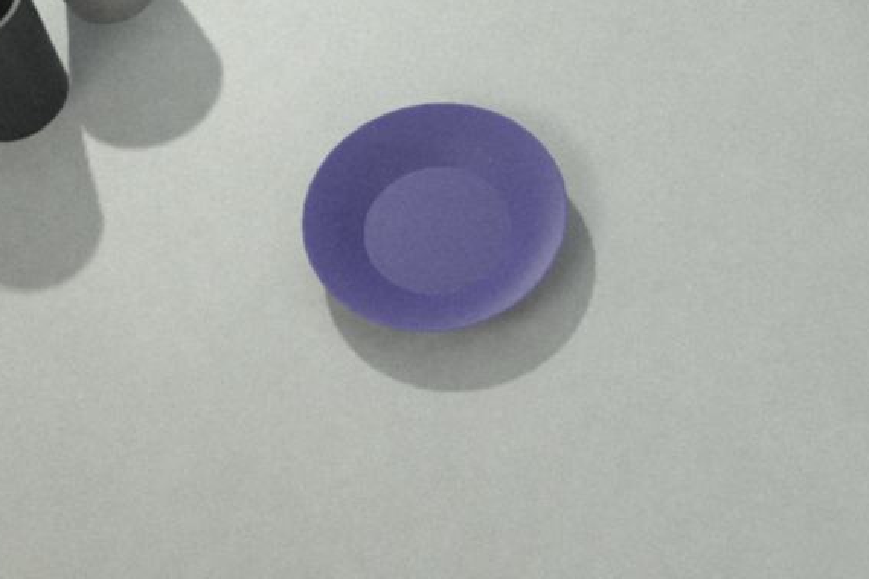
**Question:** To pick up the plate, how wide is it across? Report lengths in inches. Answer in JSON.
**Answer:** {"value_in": 5.6}

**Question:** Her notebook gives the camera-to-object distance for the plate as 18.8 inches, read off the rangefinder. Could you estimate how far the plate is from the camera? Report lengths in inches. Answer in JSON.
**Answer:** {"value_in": 18.8}

